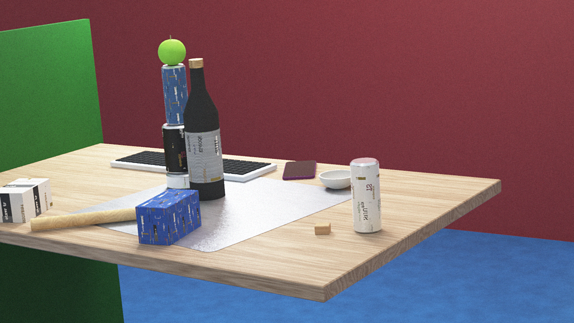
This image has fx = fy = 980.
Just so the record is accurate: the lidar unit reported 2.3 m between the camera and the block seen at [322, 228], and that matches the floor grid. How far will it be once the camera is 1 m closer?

1.3 m

